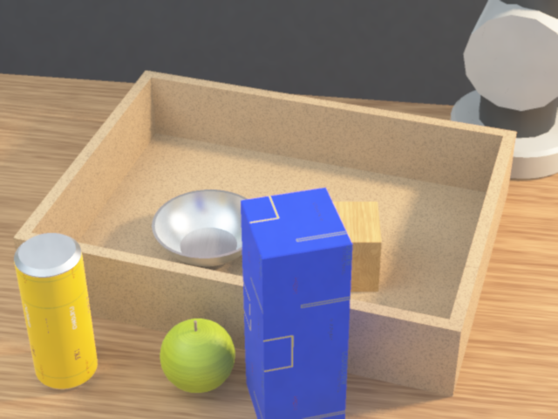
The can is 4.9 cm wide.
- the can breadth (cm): 4.9
